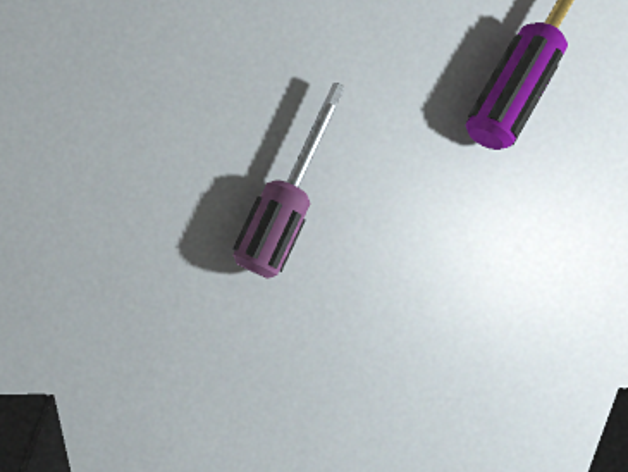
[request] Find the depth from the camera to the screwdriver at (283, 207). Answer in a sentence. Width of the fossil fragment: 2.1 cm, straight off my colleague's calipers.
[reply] The screwdriver at (283, 207) has a depth from the camera of 26.7 cm.
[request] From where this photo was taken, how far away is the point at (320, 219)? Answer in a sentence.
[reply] The point at (320, 219) has a depth from the camera of 29.8 cm.
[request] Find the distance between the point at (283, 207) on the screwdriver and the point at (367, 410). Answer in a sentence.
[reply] From the point at (283, 207) on the screwdriver to the point at (367, 410) it is 11.4 cm.
